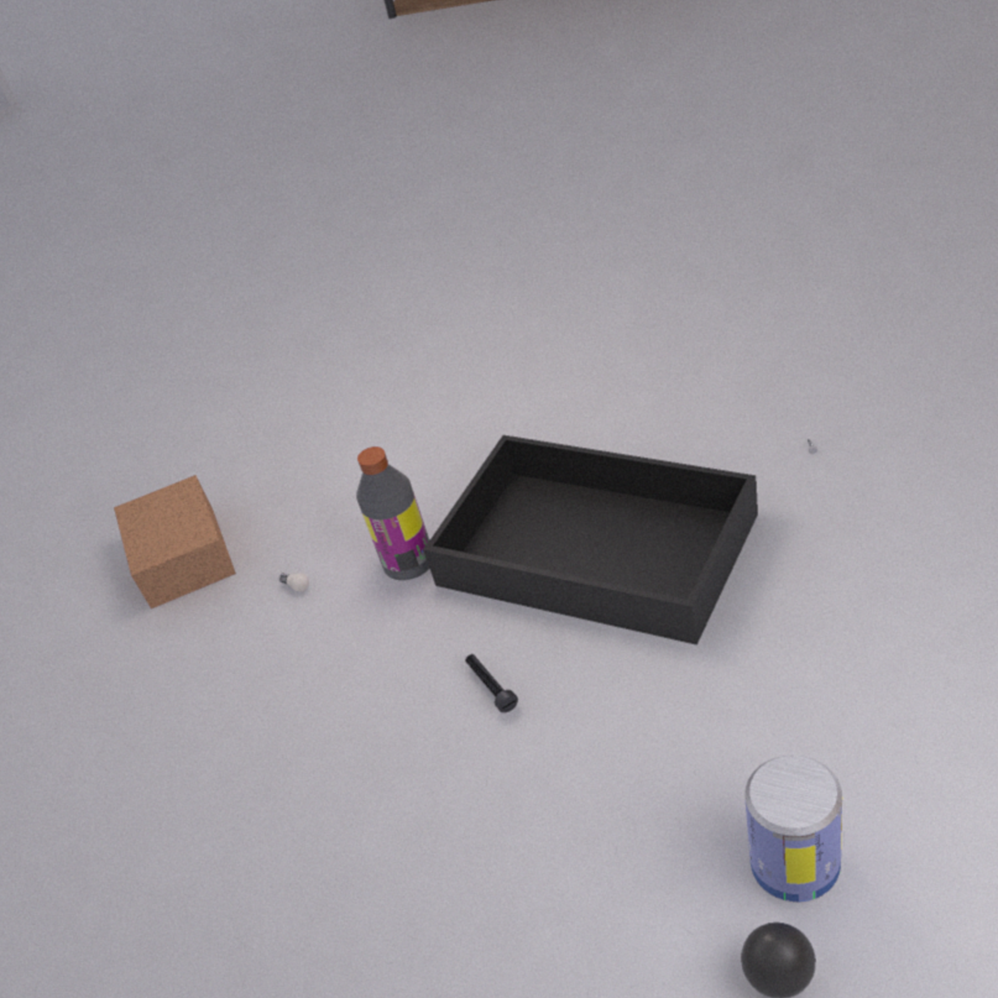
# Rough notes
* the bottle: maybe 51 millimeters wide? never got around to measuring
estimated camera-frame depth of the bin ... 1299 millimeters
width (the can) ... 71 millimeters
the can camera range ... 887 millimeters
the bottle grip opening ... 59 millimeters
